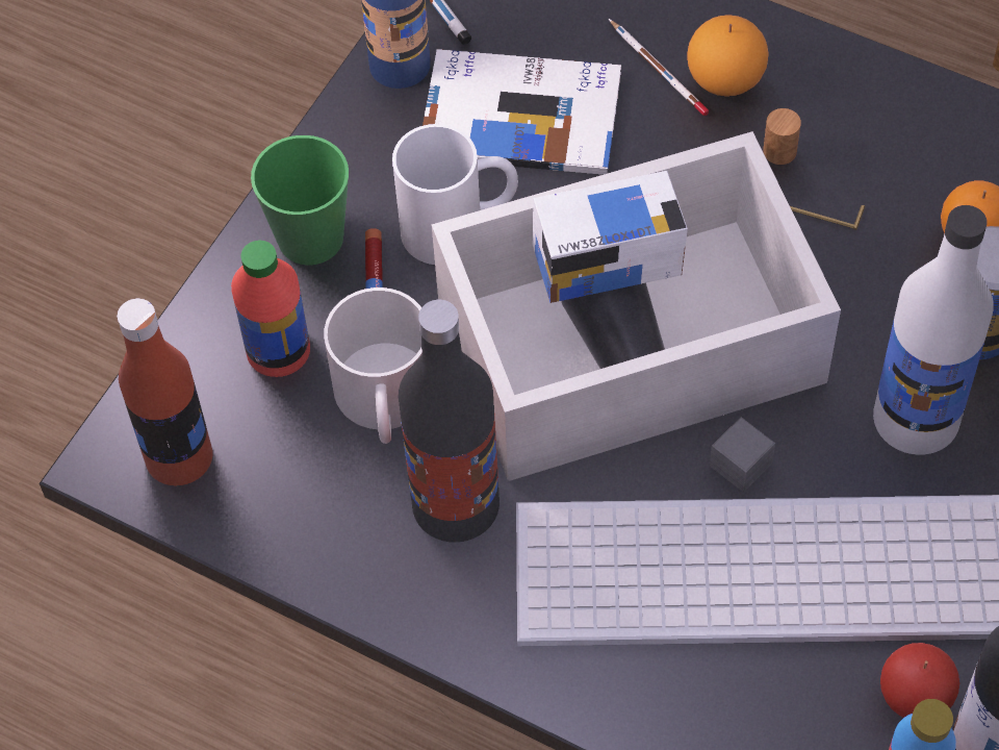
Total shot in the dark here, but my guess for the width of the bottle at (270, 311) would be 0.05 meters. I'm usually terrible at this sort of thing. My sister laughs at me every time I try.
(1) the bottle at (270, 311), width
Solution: 0.06 meters
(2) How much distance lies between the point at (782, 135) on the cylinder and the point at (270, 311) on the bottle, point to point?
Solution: 0.51 meters
